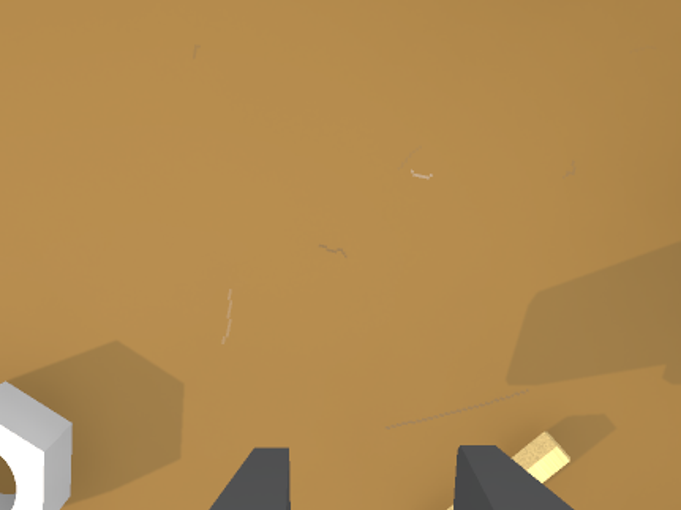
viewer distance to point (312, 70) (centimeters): 11.5
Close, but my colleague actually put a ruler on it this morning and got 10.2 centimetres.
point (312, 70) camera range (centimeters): 10.2
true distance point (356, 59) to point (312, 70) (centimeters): 0.7
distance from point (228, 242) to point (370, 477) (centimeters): 4.8
